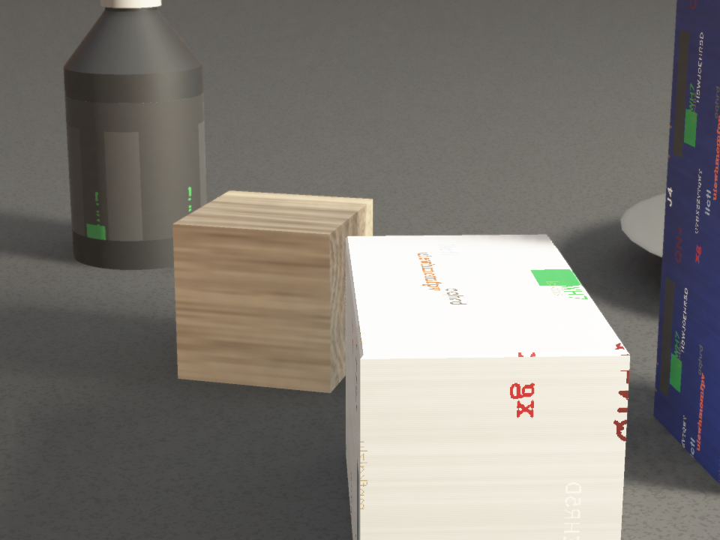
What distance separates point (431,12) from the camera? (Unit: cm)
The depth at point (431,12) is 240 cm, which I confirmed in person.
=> 240
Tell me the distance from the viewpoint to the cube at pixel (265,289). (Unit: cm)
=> 64.2
